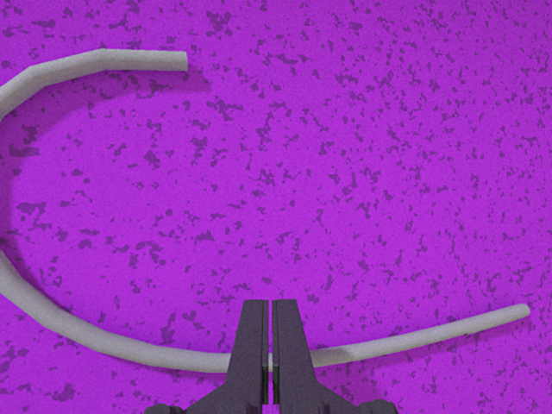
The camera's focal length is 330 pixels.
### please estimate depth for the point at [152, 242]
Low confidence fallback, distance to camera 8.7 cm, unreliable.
11.7 cm

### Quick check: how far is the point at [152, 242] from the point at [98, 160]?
3.3 cm

